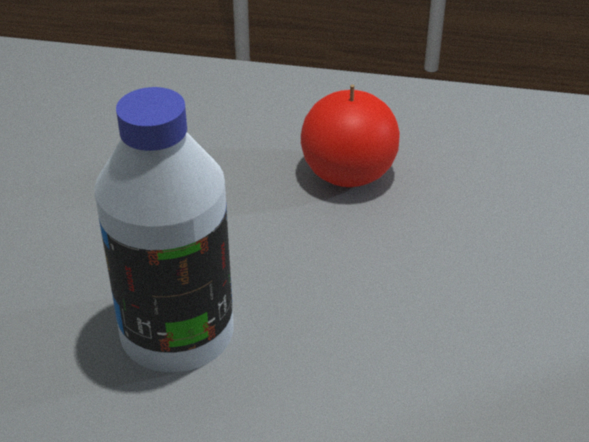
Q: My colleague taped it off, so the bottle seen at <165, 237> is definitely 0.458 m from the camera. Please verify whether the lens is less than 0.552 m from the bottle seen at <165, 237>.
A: Yes.
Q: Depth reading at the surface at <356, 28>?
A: The depth of the surface at <356, 28> is 2.229 m.
